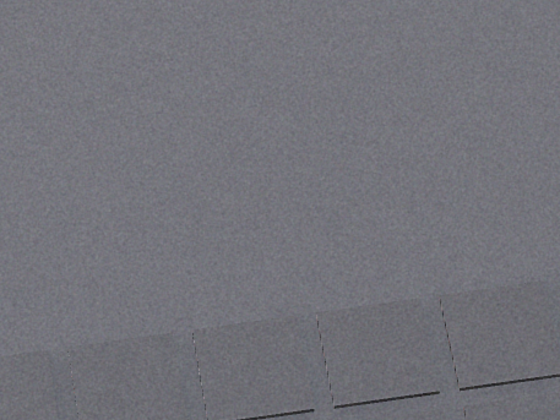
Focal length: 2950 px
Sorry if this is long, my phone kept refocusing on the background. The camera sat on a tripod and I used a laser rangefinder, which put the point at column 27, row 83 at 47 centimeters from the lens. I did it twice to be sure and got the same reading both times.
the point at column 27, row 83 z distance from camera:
47 centimeters.
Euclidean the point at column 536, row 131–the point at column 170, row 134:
5.7 centimeters.
